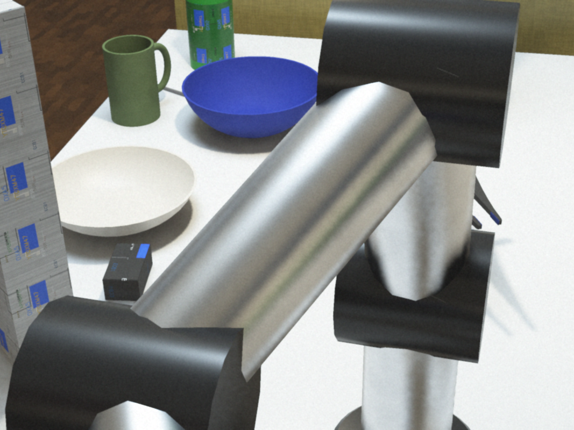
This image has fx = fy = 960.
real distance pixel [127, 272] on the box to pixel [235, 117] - 29.9 cm
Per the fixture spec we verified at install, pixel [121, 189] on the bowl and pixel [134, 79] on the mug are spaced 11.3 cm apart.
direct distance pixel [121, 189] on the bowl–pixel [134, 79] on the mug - 11.3 cm
